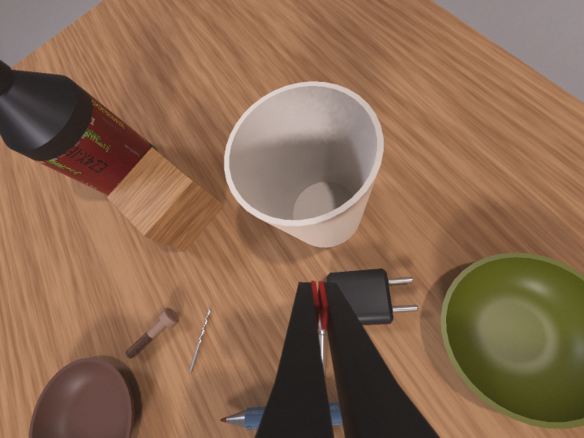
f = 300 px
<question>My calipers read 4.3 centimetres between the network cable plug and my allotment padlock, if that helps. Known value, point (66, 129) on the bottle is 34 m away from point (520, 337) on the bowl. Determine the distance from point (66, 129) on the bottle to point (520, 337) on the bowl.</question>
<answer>That 34 m doesn't fit this picture. I'd estimate 33.7 centimetres.</answer>
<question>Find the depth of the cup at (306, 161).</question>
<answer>~23.1 centimetres</answer>
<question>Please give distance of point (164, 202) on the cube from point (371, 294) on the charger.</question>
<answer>~16.5 centimetres</answer>
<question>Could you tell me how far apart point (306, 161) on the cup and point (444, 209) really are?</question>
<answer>~11.2 centimetres</answer>
